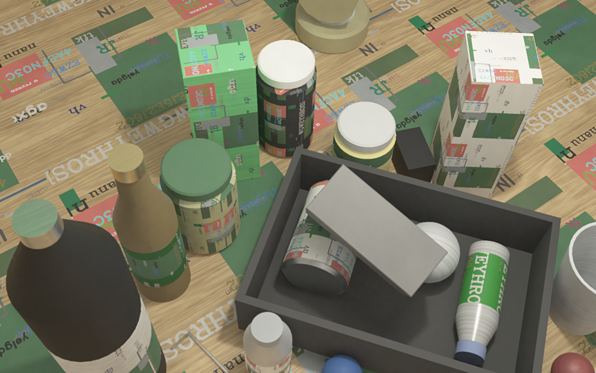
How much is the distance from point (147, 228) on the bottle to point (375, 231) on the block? Roughly 214 millimeters in a straight line.
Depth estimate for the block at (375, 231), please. It's about 654 millimeters away.
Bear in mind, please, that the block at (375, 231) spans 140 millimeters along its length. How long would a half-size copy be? It works out to 70 millimeters.
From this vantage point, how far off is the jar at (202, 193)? 751 millimeters from the camera.
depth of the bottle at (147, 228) The camera is 691 millimeters from the bottle at (147, 228).
